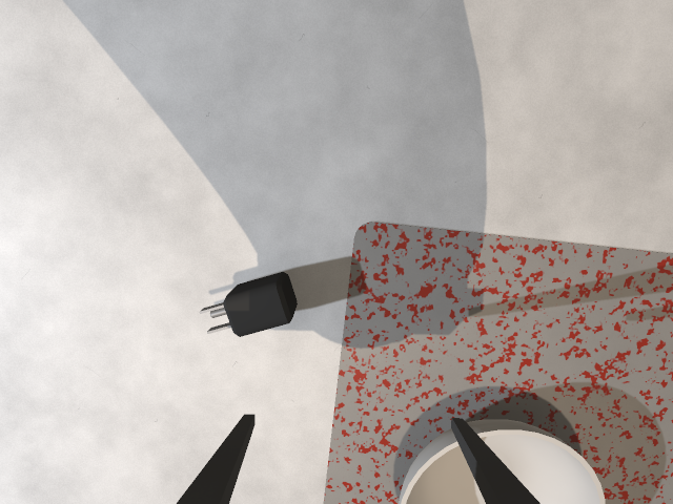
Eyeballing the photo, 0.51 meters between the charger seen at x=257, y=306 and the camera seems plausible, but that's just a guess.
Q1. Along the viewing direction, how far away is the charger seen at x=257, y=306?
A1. 0.203 meters

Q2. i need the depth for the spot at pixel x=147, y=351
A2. 0.244 meters

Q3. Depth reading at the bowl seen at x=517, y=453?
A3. 0.251 meters

